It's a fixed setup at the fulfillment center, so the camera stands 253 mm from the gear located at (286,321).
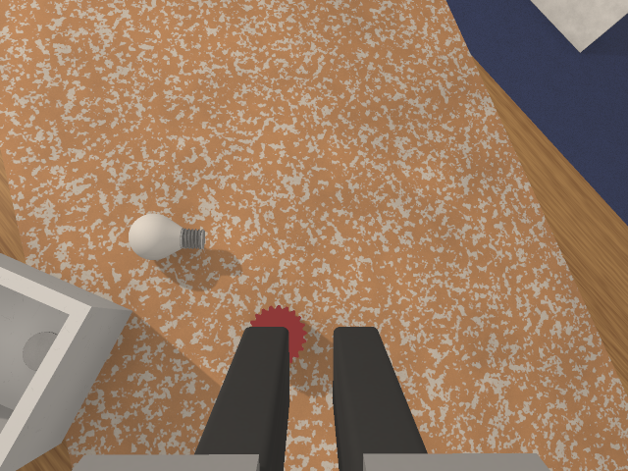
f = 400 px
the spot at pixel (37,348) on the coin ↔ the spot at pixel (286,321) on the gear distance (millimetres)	155
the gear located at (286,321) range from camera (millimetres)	253
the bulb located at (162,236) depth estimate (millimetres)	250
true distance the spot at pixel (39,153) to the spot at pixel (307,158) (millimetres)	189
